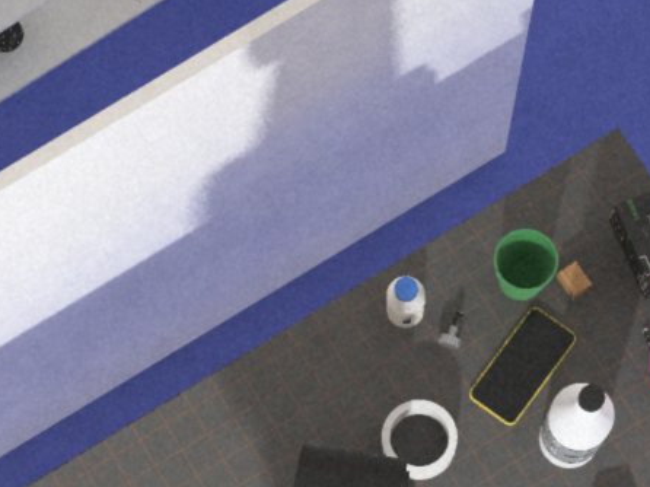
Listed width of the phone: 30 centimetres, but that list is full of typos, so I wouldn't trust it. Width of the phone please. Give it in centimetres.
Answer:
7
